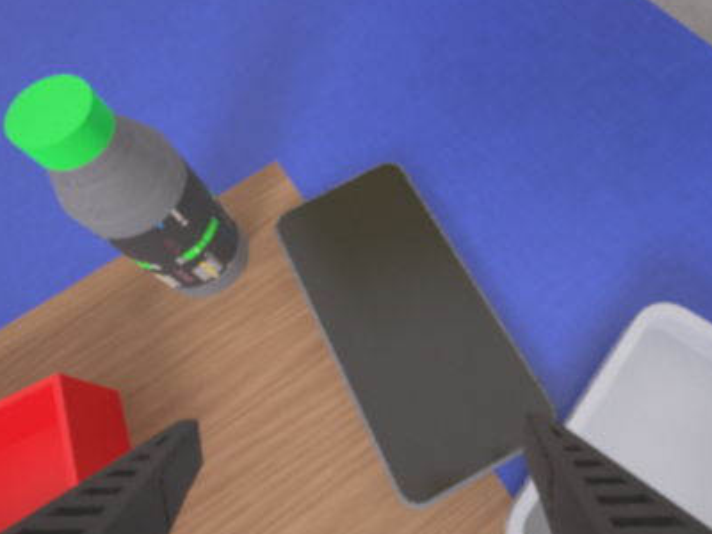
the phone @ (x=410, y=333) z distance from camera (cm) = 24.7
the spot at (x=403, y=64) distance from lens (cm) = 32
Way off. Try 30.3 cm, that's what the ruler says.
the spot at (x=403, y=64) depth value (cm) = 30.3
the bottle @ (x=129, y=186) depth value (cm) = 19
